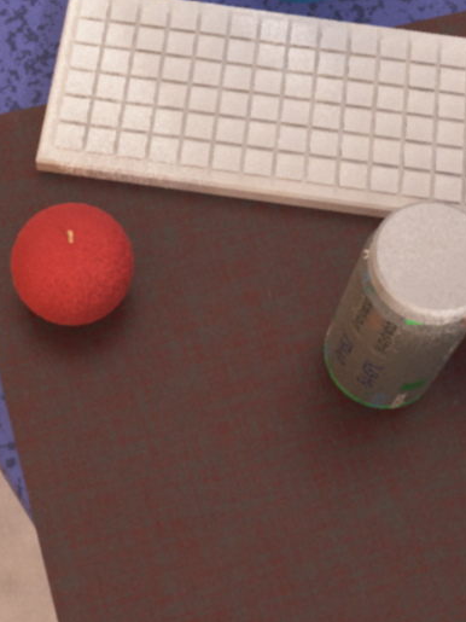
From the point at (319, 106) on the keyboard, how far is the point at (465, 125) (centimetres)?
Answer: 9.1 cm
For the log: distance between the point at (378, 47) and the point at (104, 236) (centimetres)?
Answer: 23.3 cm
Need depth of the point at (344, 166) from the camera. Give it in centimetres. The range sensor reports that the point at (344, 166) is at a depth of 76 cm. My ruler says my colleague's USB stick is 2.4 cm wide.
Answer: 76 cm
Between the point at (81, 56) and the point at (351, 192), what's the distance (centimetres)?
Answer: 18.6 cm
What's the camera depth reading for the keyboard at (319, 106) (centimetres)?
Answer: 77.4 cm
